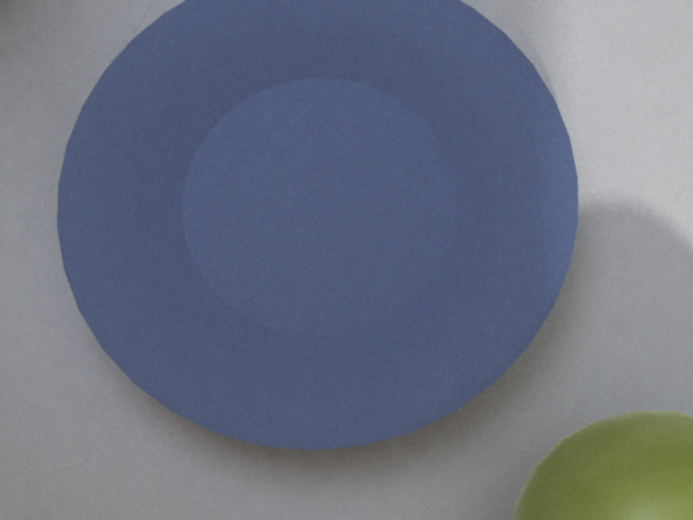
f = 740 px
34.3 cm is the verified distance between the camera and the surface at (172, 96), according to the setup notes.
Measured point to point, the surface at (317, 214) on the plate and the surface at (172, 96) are 8.8 cm apart.
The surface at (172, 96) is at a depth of 34.3 cm.
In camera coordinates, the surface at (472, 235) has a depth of 32.6 cm.
